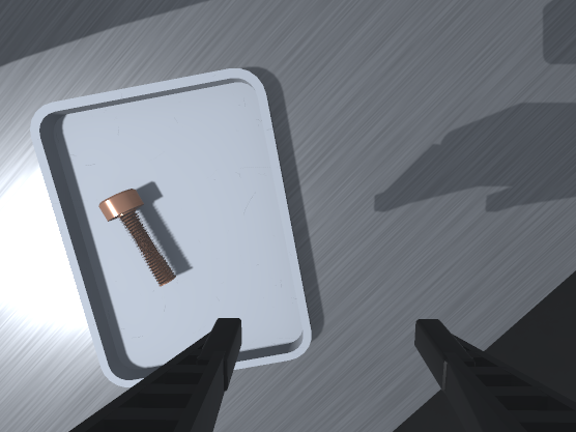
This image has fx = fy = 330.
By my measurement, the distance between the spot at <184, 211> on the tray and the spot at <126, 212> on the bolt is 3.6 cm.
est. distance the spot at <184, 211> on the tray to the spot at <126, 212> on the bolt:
3.6 cm
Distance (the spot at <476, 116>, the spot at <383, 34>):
8.3 cm
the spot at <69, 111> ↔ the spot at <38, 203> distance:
7.1 cm
